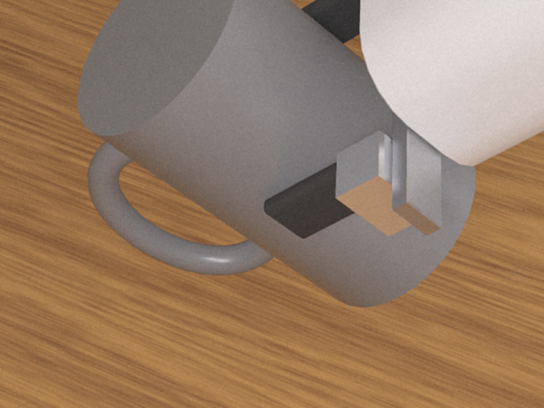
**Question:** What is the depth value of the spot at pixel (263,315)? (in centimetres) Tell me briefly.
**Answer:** Its depth is about 95.7cm.

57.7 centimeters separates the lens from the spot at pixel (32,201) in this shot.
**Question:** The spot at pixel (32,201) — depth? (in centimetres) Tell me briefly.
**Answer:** Based on your figure, 57.7cm.

